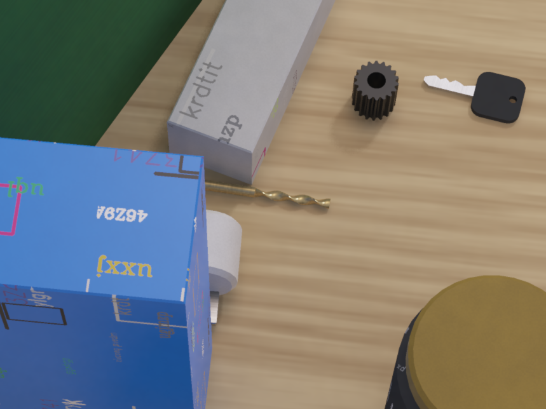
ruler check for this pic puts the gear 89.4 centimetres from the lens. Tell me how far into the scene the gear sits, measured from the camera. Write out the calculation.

Depth ≈ 89.4 cm (as stated)
So the depth is 89.4 cm.
